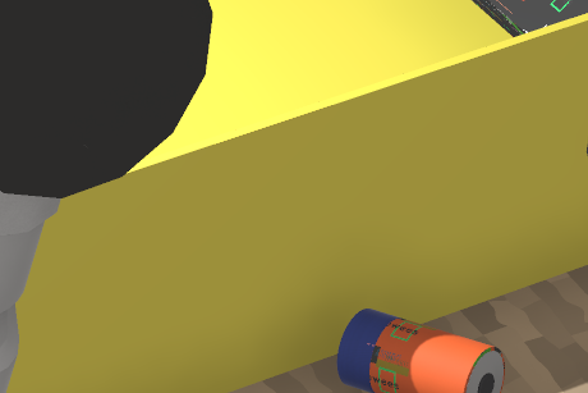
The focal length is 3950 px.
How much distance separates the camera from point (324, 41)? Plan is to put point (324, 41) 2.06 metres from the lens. about 1.86 metres
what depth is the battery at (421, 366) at about 1.6 metres
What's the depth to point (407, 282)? about 1.65 metres
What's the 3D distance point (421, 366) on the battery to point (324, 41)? about 0.31 metres
